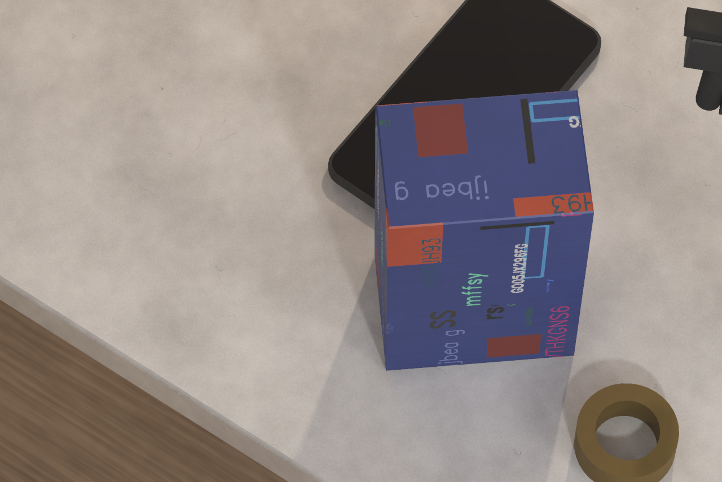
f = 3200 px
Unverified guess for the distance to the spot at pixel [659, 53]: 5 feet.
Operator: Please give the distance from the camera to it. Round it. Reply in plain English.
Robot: Seen from the camera, the spot at pixel [659, 53] lies at a depth of 6 feet.
